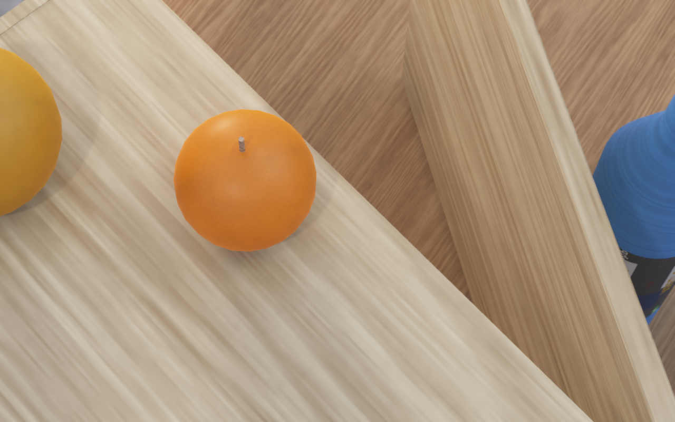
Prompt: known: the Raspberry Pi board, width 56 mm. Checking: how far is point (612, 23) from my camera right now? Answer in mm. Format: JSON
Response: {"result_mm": 1047}

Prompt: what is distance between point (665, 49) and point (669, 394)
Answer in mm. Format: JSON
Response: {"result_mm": 477}

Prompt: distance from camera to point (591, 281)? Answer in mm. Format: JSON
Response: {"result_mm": 659}

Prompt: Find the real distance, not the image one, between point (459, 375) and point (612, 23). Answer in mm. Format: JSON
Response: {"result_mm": 503}

